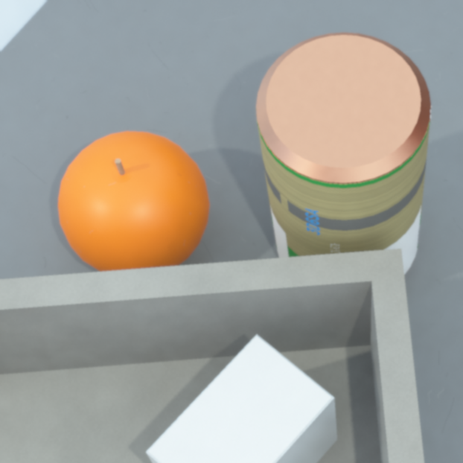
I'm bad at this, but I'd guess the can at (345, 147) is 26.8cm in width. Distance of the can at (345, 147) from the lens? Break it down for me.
Physical size ≈ 6.4 cm
Endpoints: (260, 142), (426, 158)
Apparent size = √((426 - 260)² + (158 - 142)²) = 167 px
Focal length ≈ 1220 px
Distance from the camera = focal length · physical size / apparent size = 1220 · 6.4 / 167 = 46.8 cm
